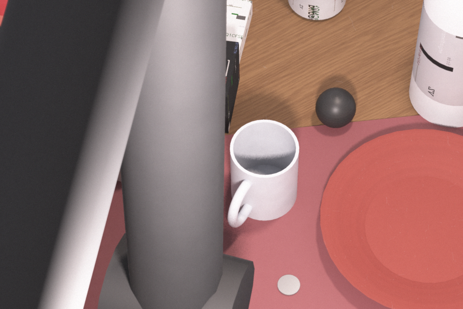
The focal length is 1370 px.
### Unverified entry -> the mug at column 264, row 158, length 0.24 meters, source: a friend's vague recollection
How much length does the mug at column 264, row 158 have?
0.1 meters

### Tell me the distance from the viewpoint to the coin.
1.35 meters

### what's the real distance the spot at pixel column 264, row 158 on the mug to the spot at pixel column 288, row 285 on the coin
0.14 meters

